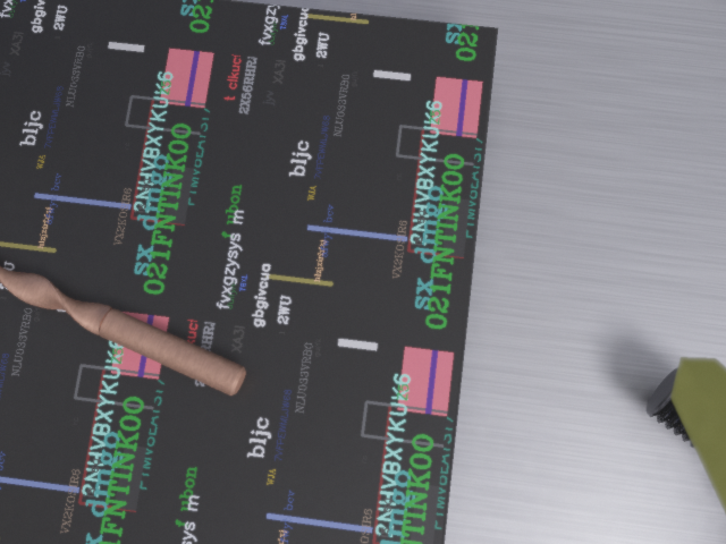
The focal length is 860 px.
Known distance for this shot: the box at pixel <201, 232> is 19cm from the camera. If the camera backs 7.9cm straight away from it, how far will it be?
It works out to 26.9cm.

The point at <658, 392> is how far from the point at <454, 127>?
7.4cm

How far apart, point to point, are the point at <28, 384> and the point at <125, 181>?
Straight line: 4.9cm.

